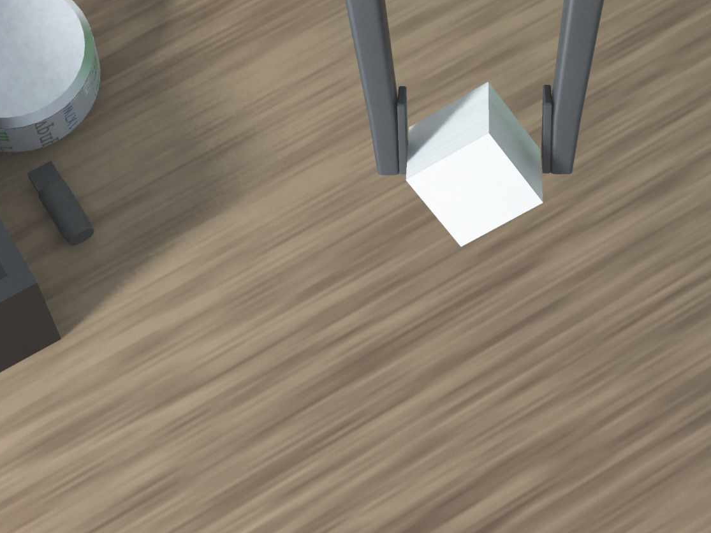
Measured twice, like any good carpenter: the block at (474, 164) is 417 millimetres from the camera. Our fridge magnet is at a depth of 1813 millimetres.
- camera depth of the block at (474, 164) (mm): 417
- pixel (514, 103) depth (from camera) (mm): 739
